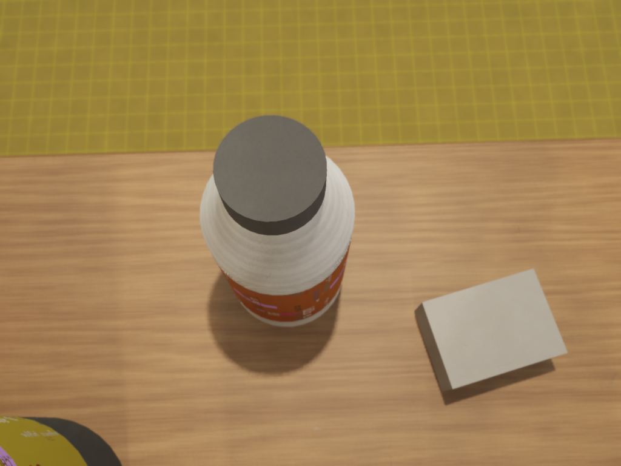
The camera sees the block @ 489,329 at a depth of 10.3 inches.
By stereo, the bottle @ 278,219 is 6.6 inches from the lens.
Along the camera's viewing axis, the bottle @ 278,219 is 6.6 inches out.
